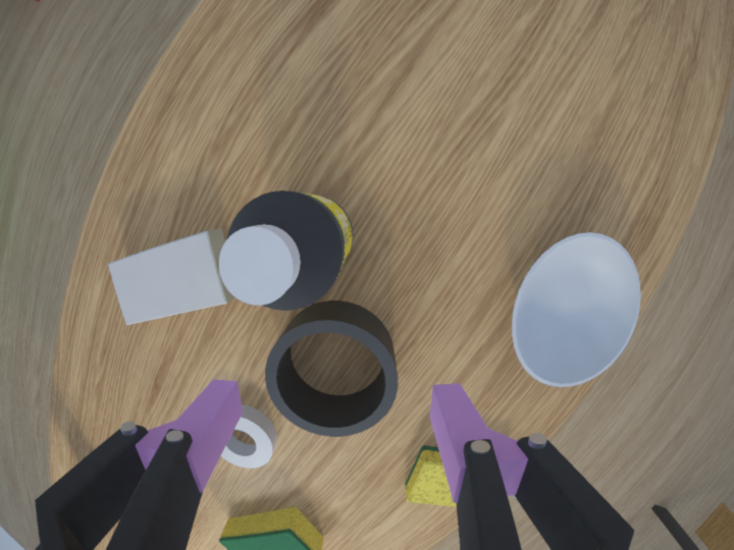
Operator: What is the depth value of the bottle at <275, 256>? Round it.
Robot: Roughly 5 in
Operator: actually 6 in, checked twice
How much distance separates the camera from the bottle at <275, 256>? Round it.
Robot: 6 in
